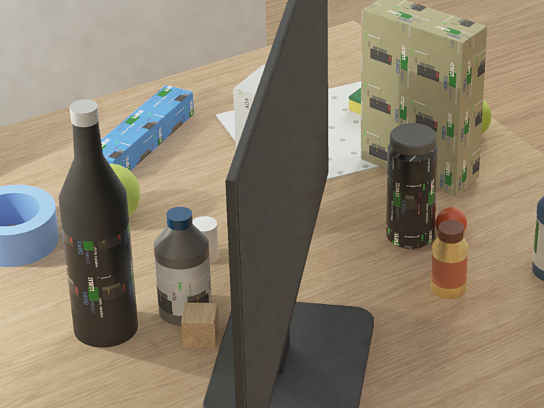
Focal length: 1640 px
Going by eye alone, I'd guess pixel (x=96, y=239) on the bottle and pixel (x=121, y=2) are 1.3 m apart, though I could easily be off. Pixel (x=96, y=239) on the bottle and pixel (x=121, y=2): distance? Around 0.95 m.
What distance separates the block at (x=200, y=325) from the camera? Around 1.88 m.
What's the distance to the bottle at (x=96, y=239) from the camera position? Around 1.82 m.
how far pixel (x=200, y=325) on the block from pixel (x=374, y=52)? Around 0.46 m.
